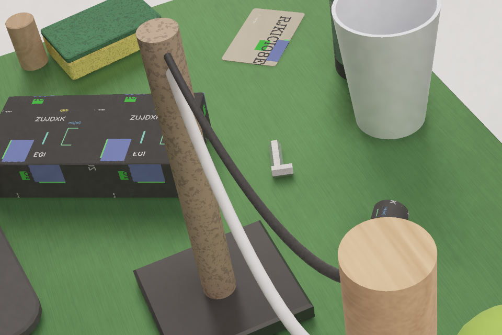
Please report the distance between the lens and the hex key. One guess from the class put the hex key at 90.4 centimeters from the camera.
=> The hex key sits about 72.5 centimeters away.
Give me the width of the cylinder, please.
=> It measures about 2.7 centimeters.
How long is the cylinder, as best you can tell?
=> I'd put the cylinder at 5.5 centimeters.
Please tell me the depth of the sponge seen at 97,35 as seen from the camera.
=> 86 centimeters or so.
